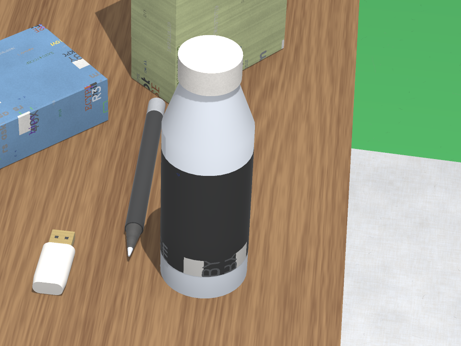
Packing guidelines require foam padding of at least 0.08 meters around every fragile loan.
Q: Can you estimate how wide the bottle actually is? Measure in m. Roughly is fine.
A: 0.04 meters
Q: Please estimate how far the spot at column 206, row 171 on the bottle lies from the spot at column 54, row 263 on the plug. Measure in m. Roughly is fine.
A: 0.11 meters
